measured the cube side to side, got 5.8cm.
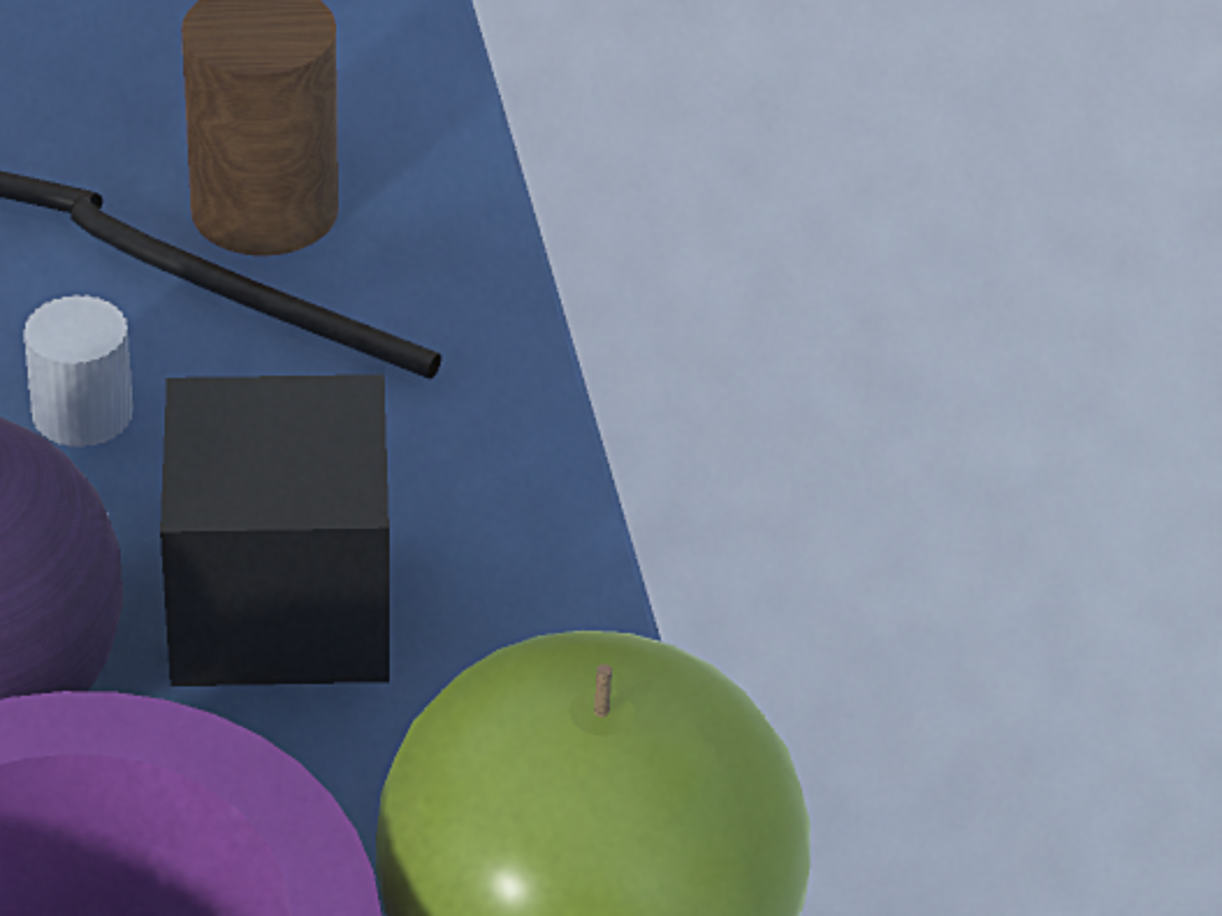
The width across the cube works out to 5.8cm.
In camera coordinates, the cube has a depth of 82.8cm.
